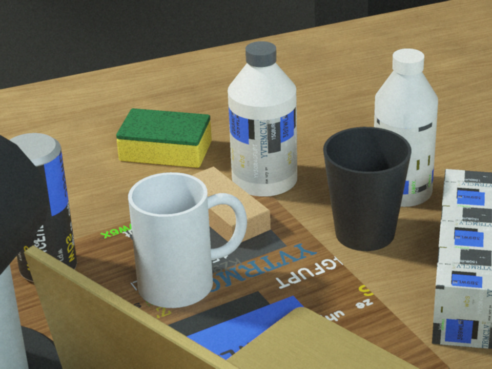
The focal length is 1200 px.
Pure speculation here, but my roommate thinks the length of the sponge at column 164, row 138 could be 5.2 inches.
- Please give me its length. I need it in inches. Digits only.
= 4
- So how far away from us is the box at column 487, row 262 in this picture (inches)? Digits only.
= 40.2
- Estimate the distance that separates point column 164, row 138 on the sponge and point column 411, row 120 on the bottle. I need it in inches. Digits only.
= 10.6
